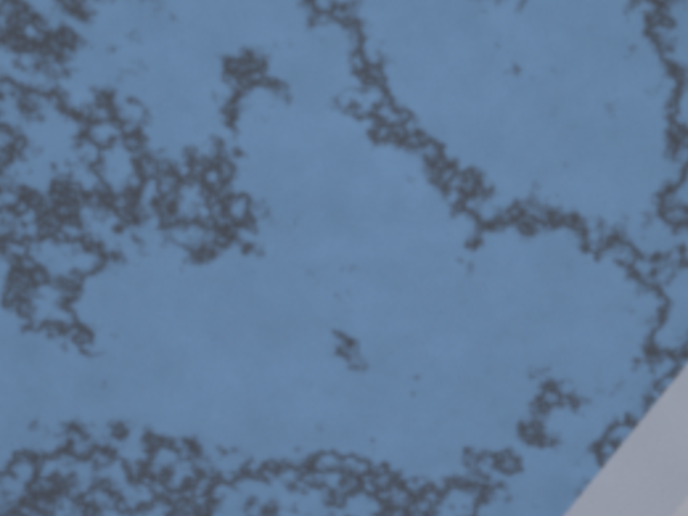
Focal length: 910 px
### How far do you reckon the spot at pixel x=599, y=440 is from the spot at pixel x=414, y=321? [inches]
11.7 inches

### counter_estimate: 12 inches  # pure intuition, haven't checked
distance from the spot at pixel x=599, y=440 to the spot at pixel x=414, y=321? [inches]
11.7 inches

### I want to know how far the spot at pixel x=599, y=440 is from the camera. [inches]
46.9 inches

